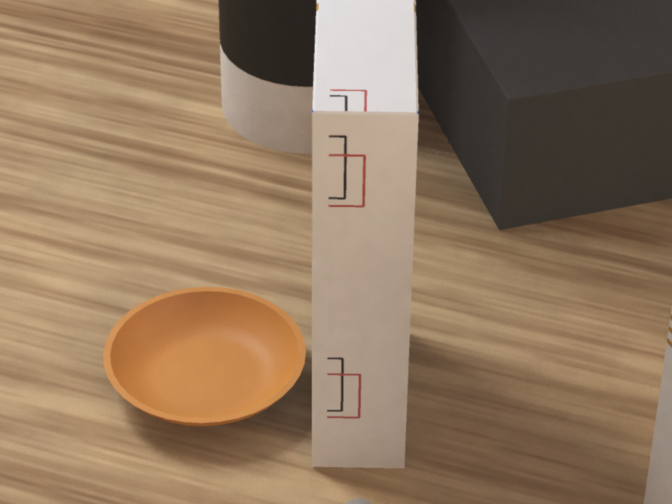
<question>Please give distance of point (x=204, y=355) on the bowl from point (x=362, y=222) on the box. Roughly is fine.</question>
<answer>approx 16 cm</answer>
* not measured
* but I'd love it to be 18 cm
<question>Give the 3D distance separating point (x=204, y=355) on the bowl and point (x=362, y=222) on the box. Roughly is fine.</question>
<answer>That's roughly 16 cm.</answer>
